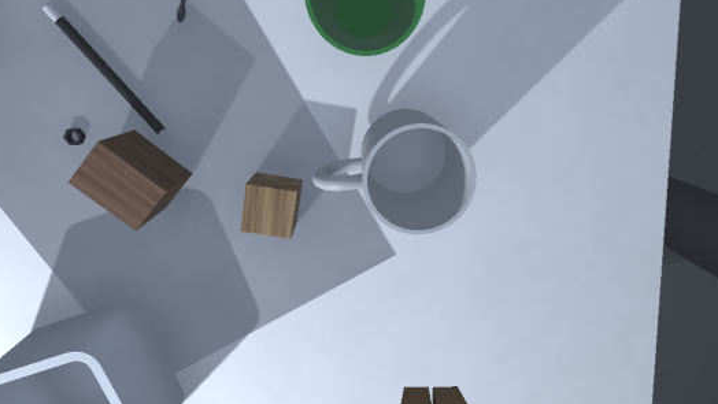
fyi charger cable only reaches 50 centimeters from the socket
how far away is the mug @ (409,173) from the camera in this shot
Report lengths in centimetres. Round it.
41 centimeters

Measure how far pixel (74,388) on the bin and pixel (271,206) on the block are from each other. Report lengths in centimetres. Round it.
28 centimeters

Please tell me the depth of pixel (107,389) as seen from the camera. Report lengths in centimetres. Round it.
38 centimeters

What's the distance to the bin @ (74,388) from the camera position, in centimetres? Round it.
47 centimeters

